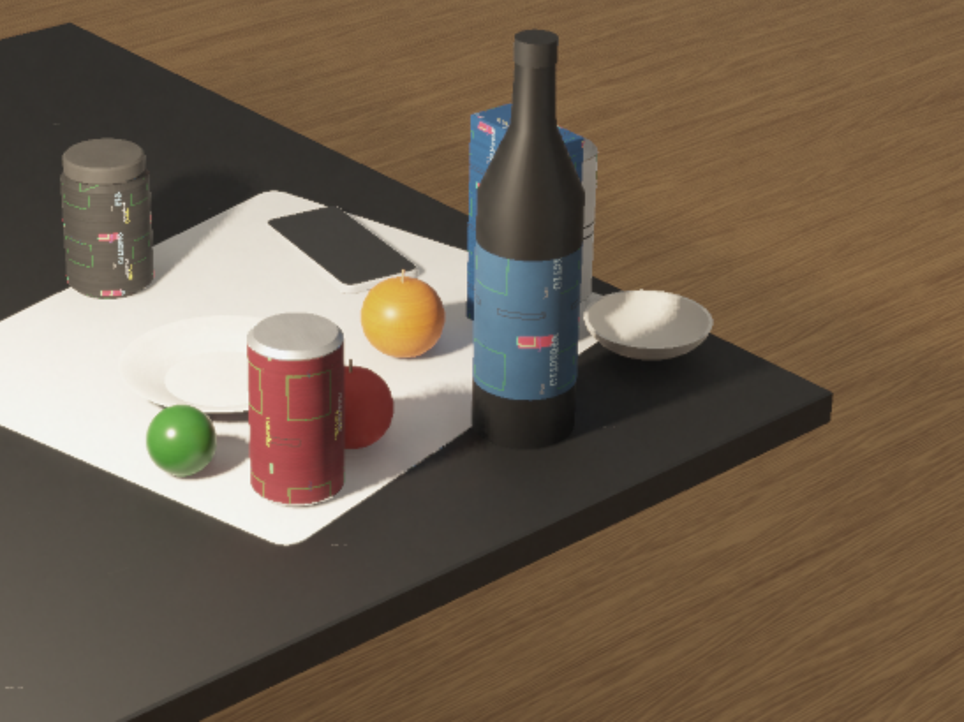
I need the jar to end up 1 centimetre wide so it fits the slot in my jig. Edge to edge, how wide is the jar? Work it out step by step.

Depth ≈ 183.5 cm
Endpoints: (64, 221), (150, 216)
Size in pixels = sqrt((150 - 64)^2 + (221 - 216)^2) = 86 px
Focal length ≈ 2280 px
True size = depth * size in pixels / focal length = 183.5 * 86 / 2280 = 6.9 cm
